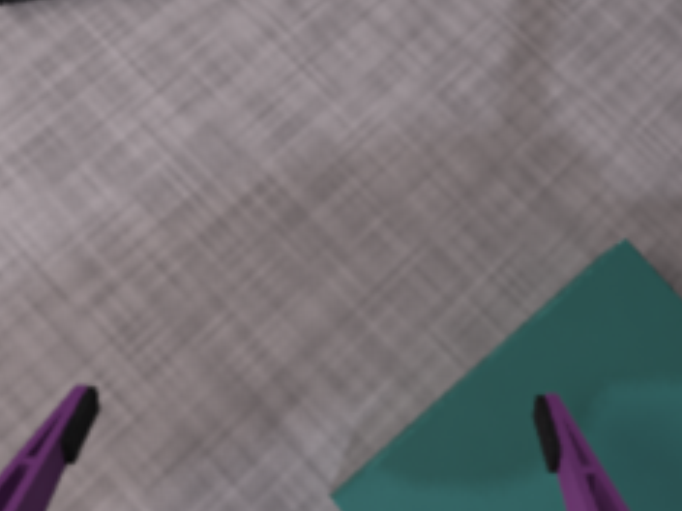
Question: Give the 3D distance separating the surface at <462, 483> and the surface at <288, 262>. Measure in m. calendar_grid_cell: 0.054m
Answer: 0.083m

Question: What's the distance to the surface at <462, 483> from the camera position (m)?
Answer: 0.217m

